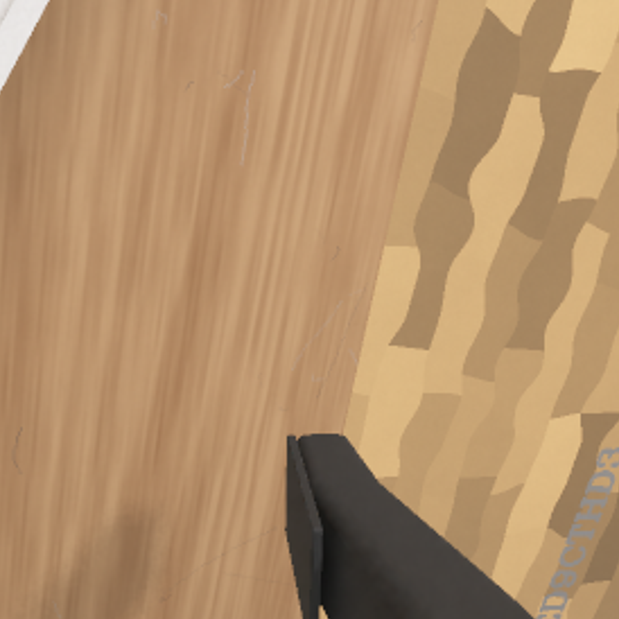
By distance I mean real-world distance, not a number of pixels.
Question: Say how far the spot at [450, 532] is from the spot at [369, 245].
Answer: 0.098m

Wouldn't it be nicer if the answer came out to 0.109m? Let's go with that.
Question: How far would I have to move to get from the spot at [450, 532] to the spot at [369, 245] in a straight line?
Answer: 0.098m

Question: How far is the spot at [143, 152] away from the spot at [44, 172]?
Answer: 0.021m

